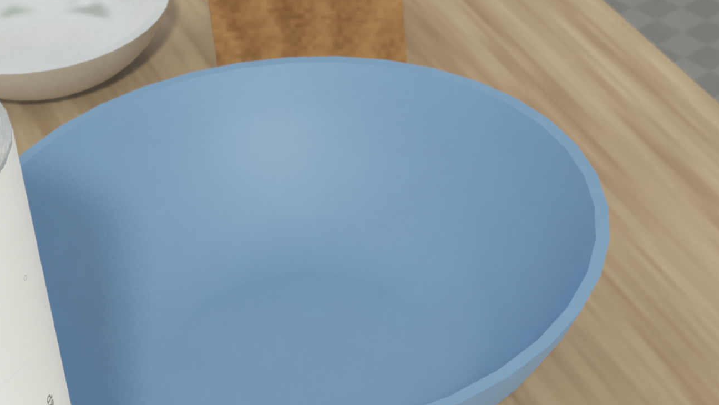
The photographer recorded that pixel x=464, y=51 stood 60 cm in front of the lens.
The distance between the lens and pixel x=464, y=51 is 60 cm.
